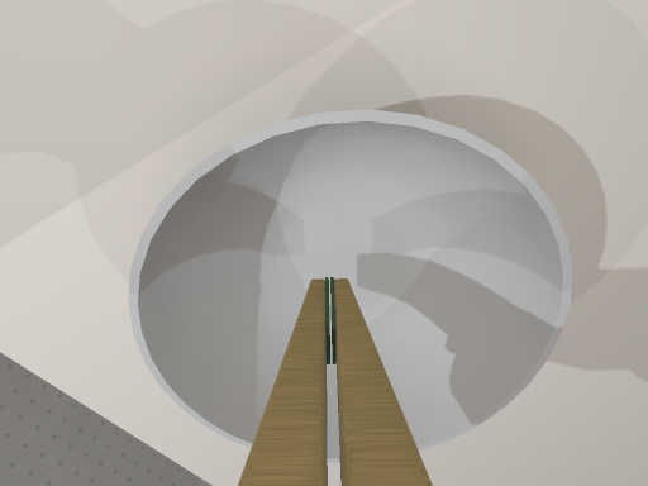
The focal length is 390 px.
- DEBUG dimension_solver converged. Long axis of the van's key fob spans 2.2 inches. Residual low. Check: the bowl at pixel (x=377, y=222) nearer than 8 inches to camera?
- yes
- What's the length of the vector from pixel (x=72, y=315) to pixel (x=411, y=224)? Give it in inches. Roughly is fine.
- 7 inches
